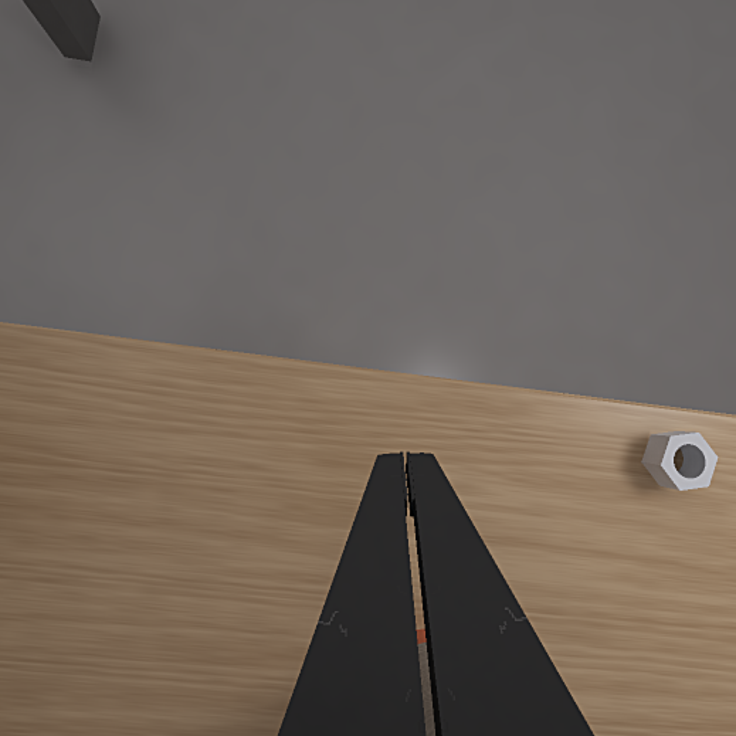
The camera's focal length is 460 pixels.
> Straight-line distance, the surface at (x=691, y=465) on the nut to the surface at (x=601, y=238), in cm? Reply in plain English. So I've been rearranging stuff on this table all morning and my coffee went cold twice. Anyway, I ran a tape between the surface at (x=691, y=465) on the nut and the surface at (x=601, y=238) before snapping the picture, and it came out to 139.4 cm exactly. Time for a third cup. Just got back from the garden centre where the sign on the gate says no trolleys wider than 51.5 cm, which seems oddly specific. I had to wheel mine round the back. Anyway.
I get 139.4 centimetres.
